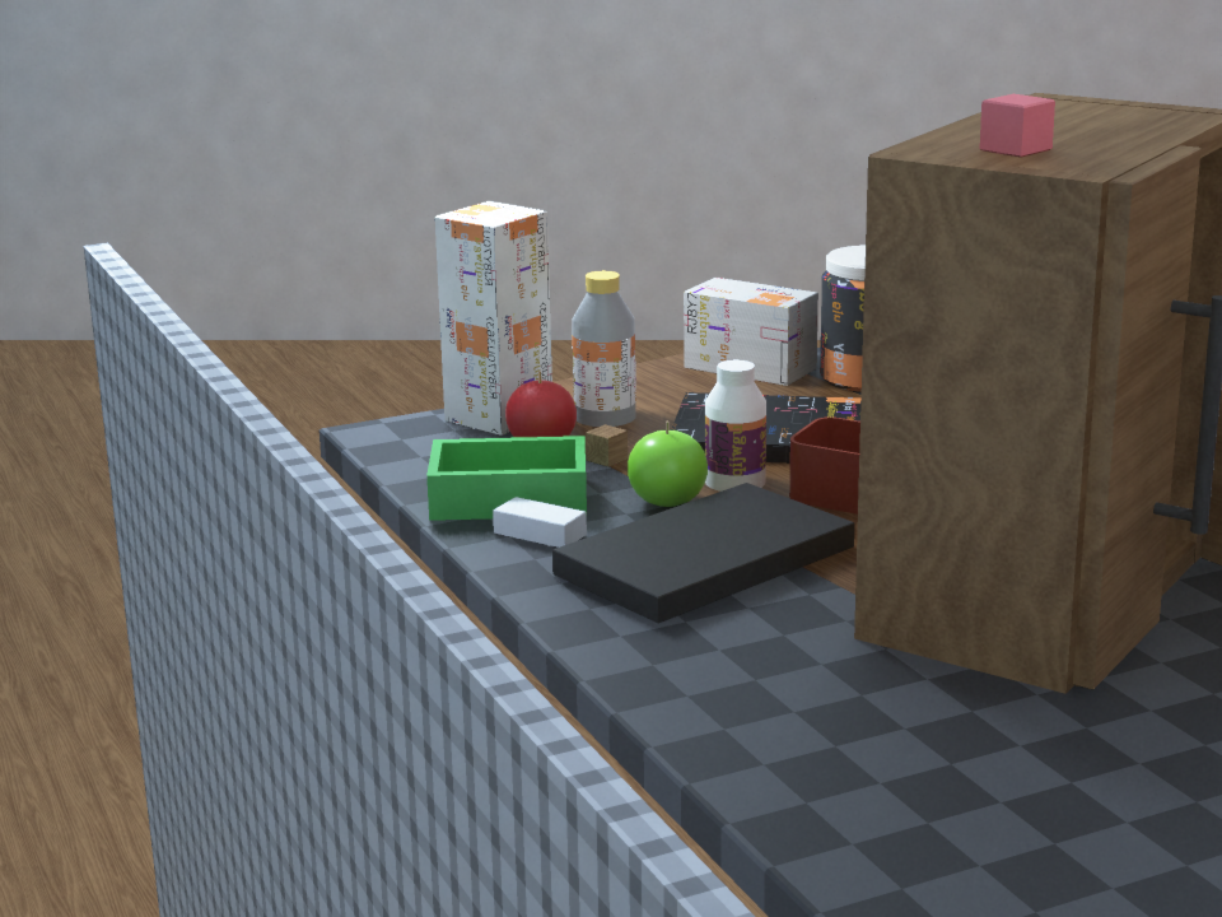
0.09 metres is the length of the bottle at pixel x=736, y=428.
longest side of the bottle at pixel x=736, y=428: 0.09 metres.
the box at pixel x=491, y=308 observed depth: 1.5 metres.
